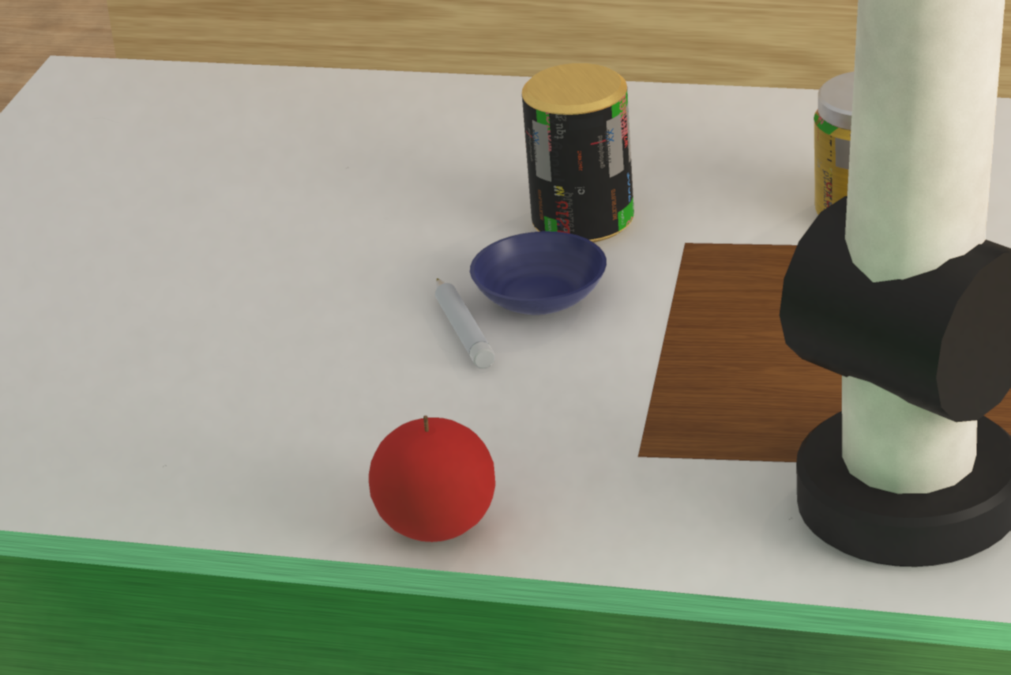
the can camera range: 1.84 m.
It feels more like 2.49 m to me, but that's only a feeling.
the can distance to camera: 1.84 m.
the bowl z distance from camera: 1.84 m.
